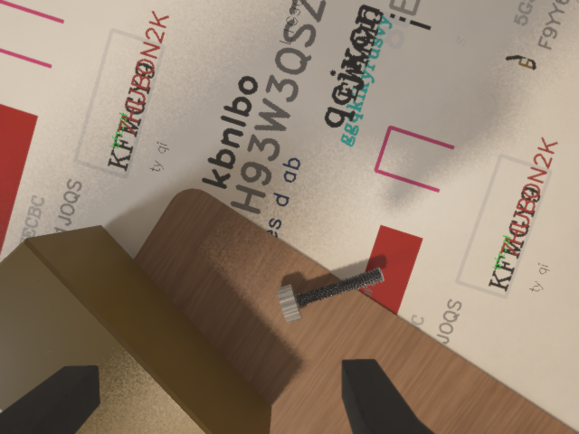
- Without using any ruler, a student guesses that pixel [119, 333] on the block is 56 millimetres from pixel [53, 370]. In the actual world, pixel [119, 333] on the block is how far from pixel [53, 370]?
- 29 millimetres.
